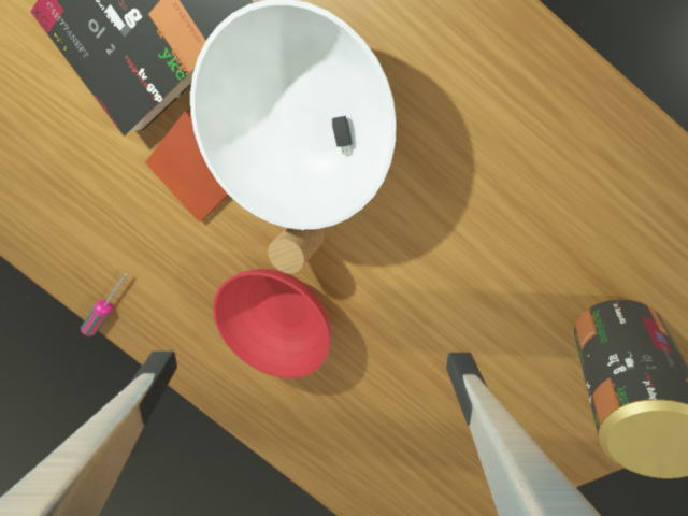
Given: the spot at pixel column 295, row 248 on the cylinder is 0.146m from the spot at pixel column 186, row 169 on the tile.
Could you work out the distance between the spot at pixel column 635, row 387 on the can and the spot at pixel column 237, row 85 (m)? 0.355
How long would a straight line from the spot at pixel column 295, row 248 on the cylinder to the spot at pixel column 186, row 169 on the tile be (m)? 0.146
